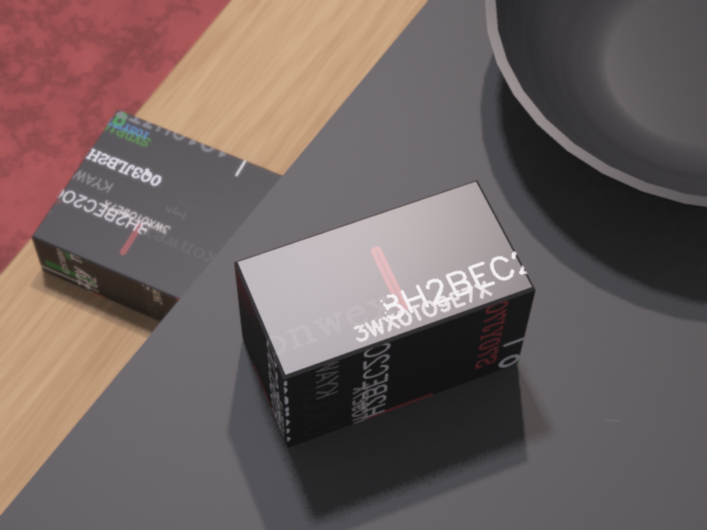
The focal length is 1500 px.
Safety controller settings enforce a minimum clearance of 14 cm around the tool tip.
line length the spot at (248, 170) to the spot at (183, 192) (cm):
3.7
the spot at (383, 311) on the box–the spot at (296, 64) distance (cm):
54
